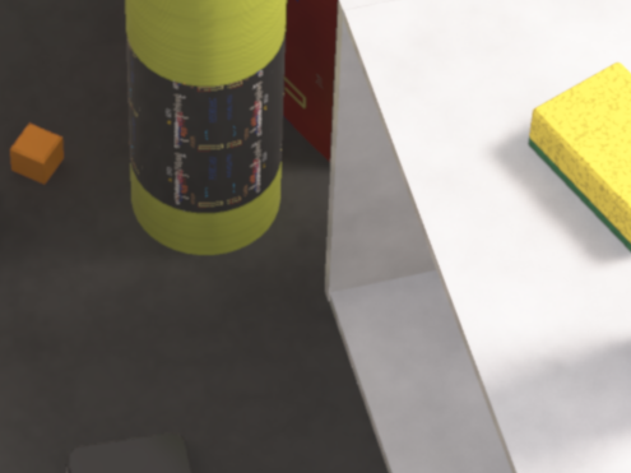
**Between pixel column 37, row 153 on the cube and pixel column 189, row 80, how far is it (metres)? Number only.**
0.17

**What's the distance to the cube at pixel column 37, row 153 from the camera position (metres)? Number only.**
1.93

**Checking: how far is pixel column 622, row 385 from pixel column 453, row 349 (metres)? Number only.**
0.32

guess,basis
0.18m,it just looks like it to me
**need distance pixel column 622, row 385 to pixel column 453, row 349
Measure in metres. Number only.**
0.32

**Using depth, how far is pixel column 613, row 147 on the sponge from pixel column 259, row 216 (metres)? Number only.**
0.35

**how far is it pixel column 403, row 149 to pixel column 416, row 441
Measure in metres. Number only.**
0.25

